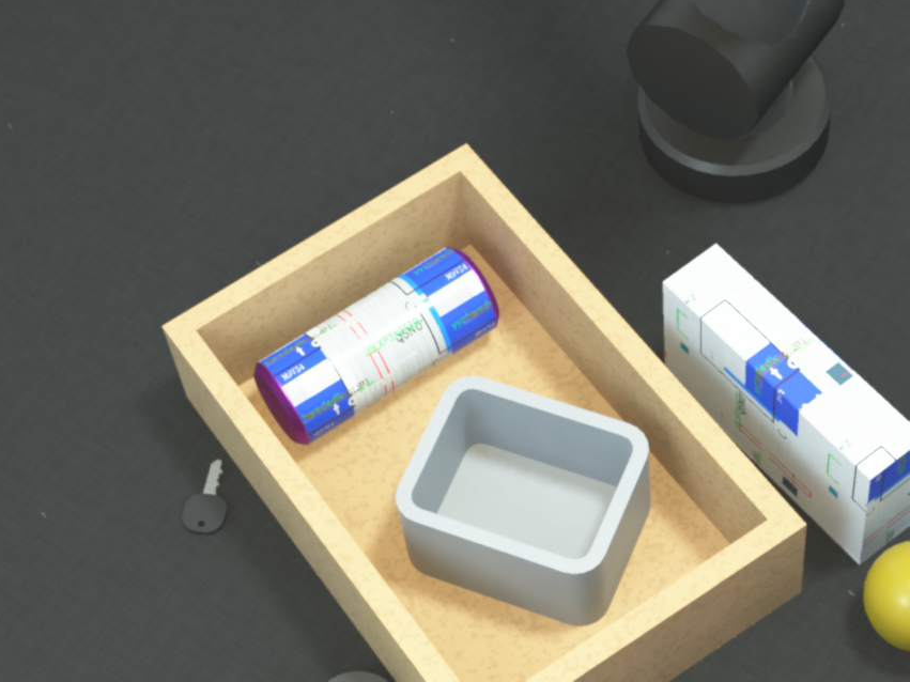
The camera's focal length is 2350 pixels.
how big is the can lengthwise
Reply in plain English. Looks like 13.9 centimeters.
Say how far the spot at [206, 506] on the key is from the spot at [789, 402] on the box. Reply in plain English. 32.6 centimeters
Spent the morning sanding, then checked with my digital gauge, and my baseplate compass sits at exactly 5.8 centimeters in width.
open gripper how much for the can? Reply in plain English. 5.2 centimeters or so.
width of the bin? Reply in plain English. About 12.7 centimeters across.
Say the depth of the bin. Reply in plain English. 126.9 centimeters.
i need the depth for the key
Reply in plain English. It's 129.1 centimeters away.
